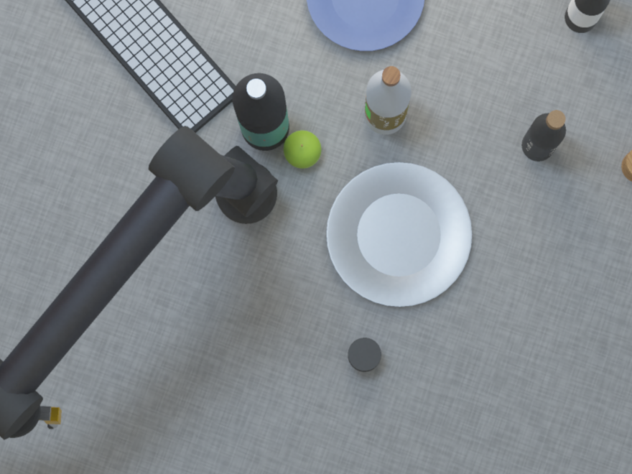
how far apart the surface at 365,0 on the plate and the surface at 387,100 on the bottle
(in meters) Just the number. 0.32
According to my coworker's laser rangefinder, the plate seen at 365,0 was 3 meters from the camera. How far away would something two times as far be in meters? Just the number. 6
